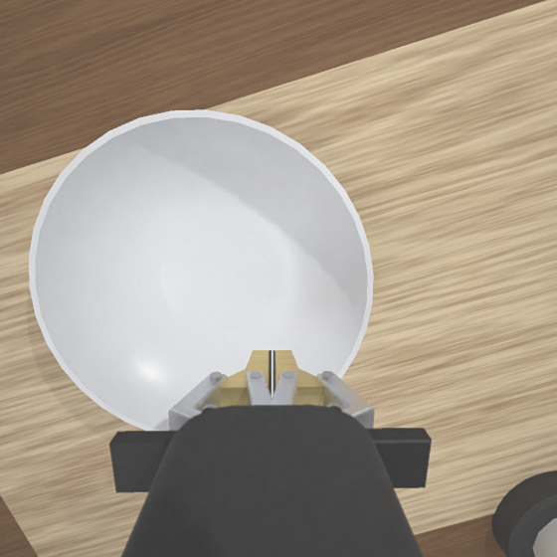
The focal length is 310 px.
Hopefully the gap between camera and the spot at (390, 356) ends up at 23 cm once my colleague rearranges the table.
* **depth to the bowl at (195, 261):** 19.3 cm
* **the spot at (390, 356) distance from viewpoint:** 21.6 cm
